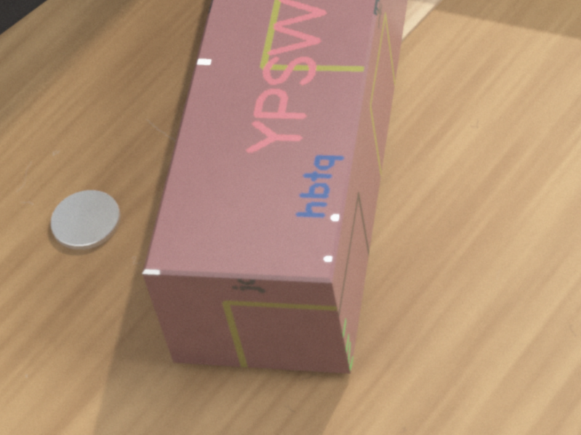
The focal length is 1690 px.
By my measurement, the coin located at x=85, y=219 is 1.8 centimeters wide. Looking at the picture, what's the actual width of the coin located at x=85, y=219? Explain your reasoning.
True size = 1.8 cm (given)
There's nothing to calculate: the width is 1.8 cm.
